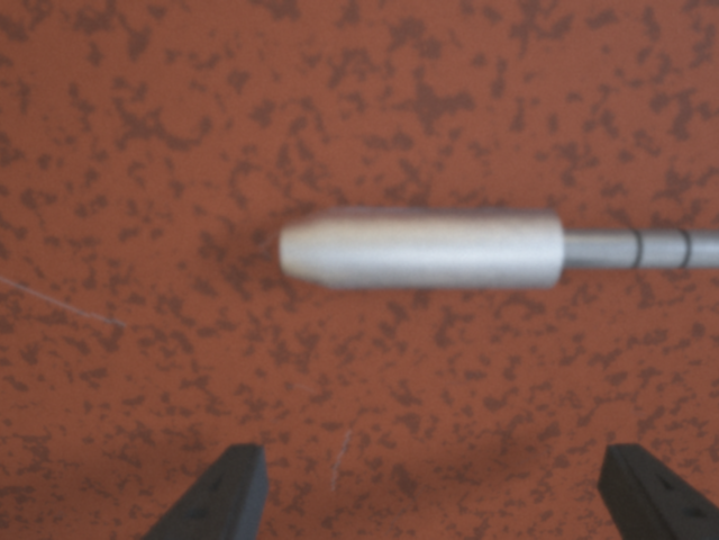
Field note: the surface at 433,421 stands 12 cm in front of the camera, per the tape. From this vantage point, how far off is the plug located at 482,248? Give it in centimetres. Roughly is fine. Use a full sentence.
The distance from the camera to the plug located at 482,248 is 9 cm.
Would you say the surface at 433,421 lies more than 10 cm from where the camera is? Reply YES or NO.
YES
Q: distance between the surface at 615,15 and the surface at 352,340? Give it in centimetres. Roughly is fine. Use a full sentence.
The surface at 615,15 and the surface at 352,340 are 8 cm apart.
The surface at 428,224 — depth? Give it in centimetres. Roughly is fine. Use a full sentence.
The distance between the lens and the surface at 428,224 is 9 cm.
